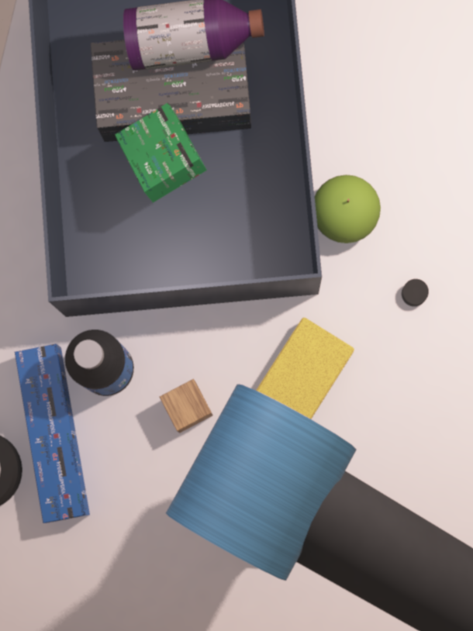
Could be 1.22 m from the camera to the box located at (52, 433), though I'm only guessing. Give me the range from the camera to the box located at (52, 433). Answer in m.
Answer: The camera is 1.48 m from the box located at (52, 433).
